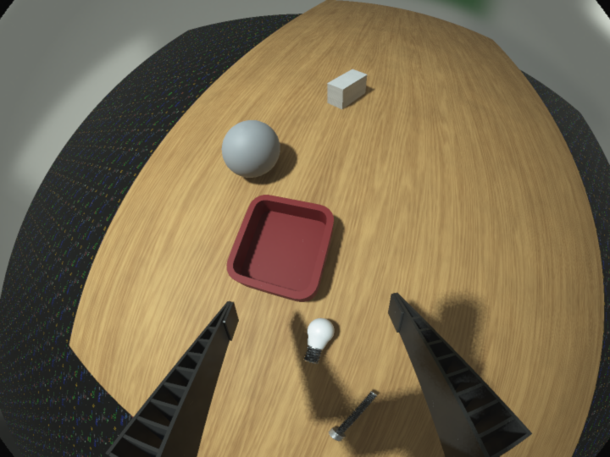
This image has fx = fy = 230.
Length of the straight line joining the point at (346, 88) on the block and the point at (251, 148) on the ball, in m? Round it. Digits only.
0.18
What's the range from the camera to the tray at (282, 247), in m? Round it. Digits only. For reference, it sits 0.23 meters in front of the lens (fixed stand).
0.23
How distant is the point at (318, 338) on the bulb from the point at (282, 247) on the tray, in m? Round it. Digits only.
0.1
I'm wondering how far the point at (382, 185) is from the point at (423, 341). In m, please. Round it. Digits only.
0.2
